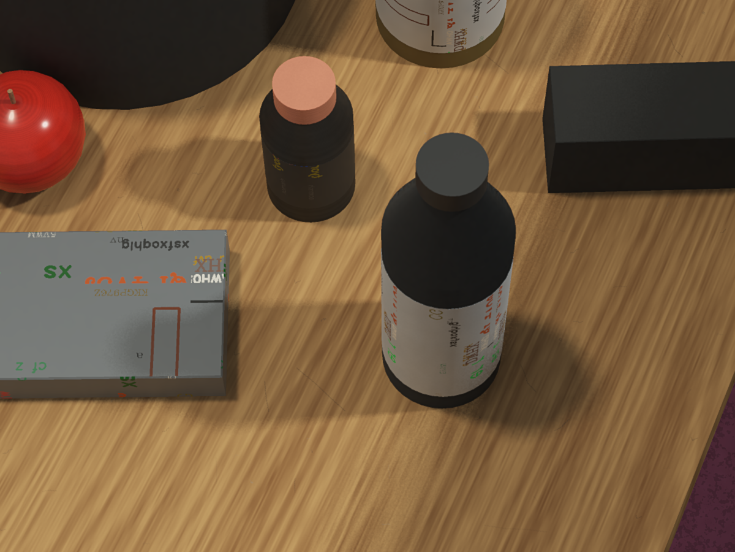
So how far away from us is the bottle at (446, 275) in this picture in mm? The bottle at (446, 275) is at a depth of 831 millimeters.
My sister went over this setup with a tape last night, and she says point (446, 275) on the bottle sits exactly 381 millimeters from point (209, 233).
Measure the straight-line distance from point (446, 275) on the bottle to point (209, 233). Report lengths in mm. Measured in 3D, the distance from point (446, 275) on the bottle to point (209, 233) is 381 millimeters.
